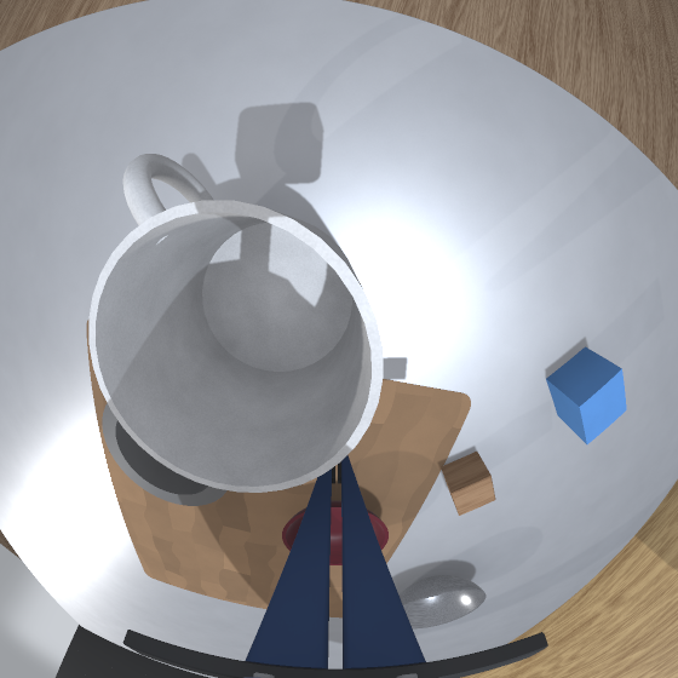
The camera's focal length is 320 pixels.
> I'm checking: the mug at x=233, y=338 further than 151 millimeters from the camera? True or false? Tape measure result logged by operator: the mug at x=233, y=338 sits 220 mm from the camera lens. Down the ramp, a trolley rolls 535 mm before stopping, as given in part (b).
true
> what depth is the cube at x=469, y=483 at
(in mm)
approximately 234 millimeters
